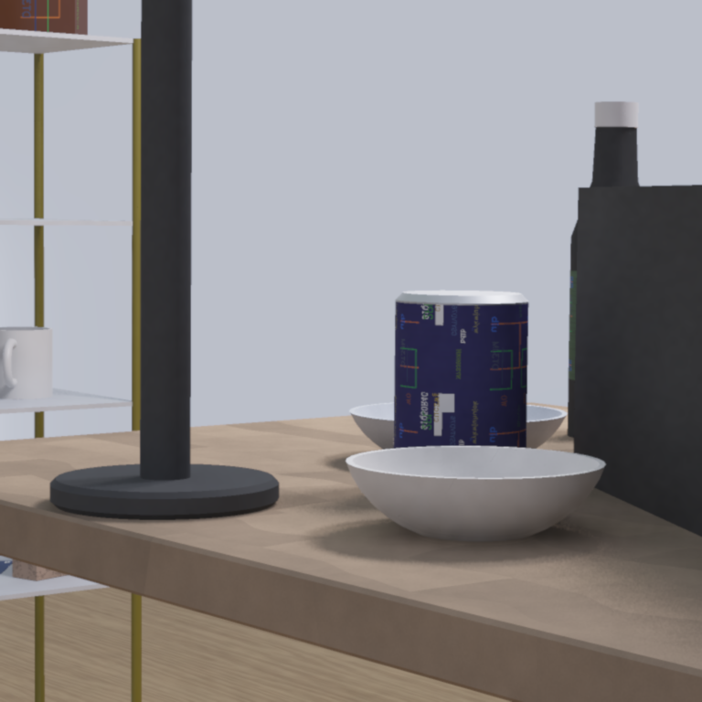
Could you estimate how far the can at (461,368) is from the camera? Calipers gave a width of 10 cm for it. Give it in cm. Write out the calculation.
Actual size = 10.0 cm, as given
Edge pixels: (395, 369), (526, 369)
Size in pixels = 526 - 395 = 131 px
Focal length: about 2020 px
Distance from the camera = focal length * actual size / size in pixels = 2020 * 10.0 / 131 = 154.2 cm
